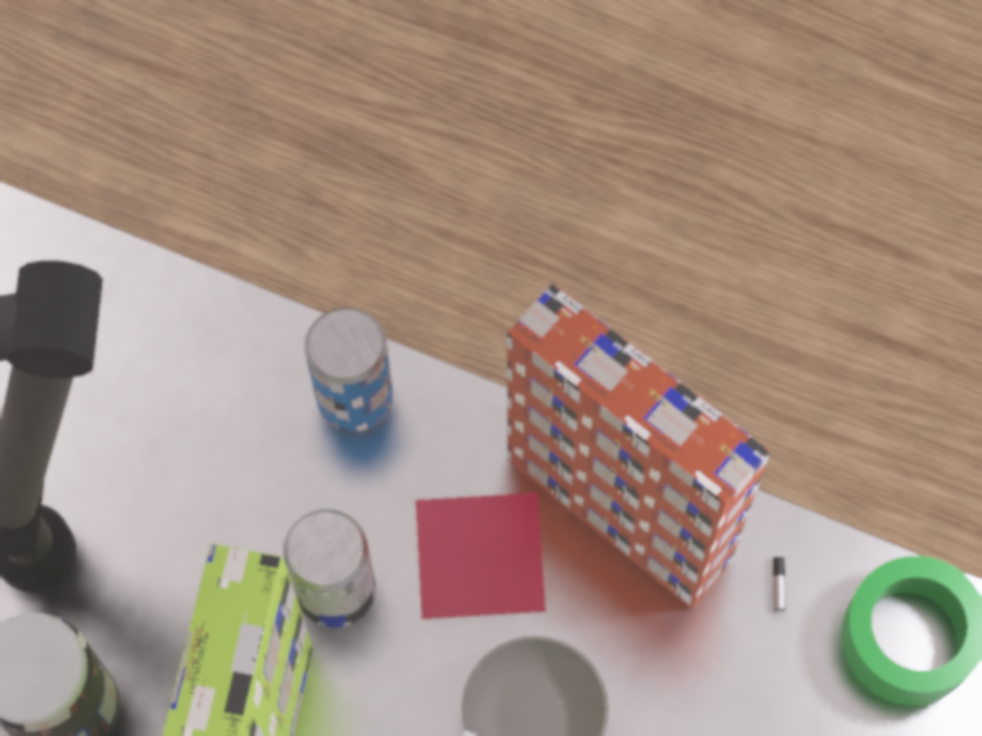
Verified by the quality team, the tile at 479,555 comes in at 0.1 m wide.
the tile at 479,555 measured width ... 0.1 m
